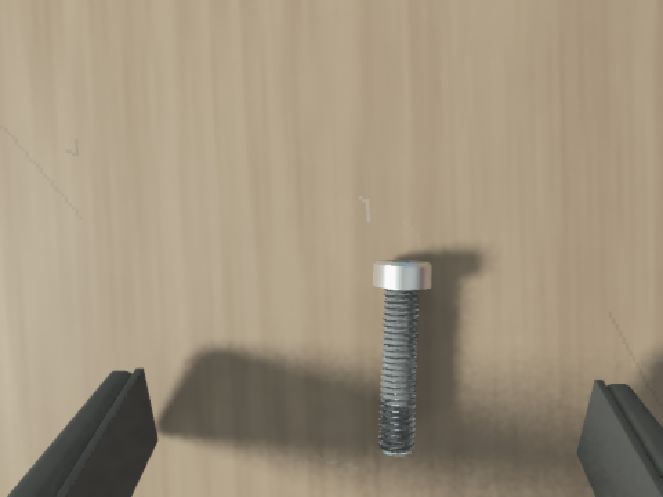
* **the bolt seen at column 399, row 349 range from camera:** 8.4 cm
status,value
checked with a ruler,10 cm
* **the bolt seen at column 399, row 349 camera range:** 10 cm
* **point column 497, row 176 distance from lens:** 10.6 cm
